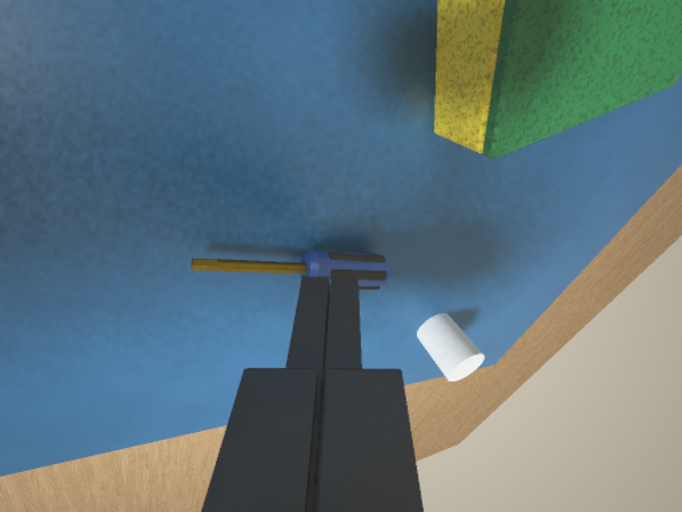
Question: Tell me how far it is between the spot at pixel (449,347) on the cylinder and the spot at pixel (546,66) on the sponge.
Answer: Around 191mm

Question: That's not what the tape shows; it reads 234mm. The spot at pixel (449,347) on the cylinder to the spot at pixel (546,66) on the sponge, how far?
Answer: 234mm

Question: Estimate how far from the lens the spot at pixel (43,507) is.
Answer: Around 1945mm

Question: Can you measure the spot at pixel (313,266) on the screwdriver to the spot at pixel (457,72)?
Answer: Around 123mm

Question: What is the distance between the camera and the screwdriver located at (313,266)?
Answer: Around 171mm

